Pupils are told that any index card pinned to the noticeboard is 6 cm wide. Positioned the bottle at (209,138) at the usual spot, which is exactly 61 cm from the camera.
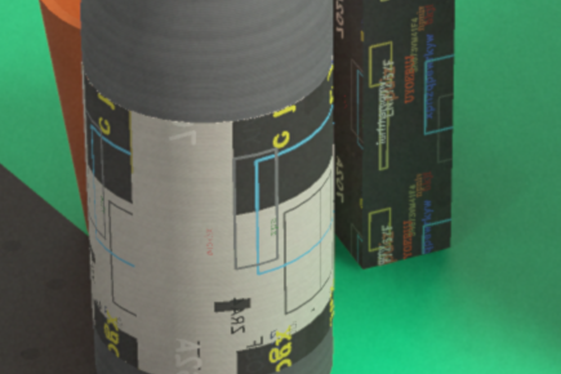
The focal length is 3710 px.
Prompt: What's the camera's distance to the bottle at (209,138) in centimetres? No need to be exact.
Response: The depth is 61 cm.

